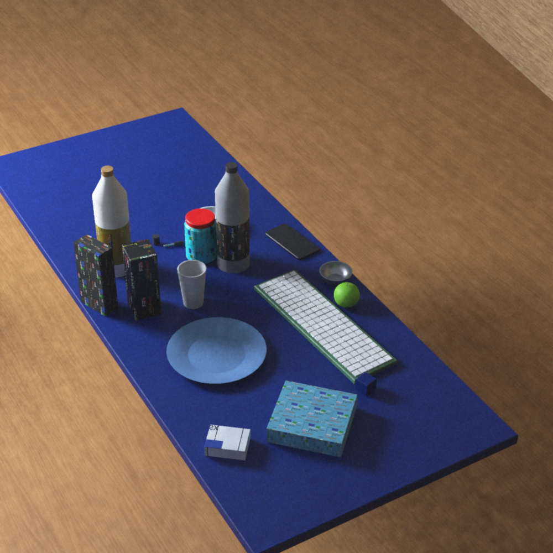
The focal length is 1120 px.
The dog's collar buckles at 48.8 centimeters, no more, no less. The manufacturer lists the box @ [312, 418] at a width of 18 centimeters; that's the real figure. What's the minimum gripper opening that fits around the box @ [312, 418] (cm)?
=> 18 cm
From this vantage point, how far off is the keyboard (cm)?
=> Roughly 287 cm
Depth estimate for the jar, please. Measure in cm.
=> Roughly 303 cm
